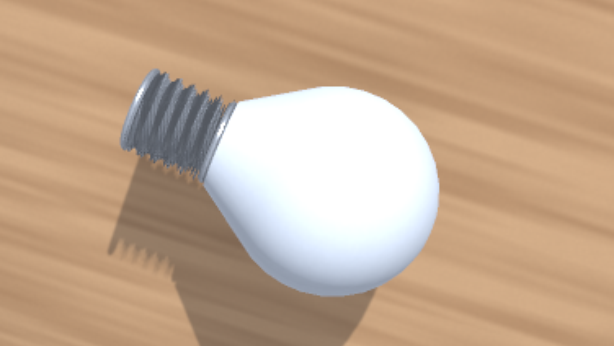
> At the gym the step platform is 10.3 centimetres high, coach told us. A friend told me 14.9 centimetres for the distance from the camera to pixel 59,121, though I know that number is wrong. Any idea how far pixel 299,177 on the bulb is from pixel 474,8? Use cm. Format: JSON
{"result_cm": 4.2}
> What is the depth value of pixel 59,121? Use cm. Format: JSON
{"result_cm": 13.3}
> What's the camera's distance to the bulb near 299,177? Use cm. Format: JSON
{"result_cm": 10.1}
